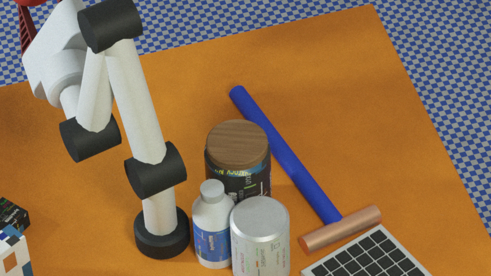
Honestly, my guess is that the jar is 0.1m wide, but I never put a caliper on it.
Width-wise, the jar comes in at 0.08m.
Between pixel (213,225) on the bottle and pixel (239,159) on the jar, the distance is 0.09m.
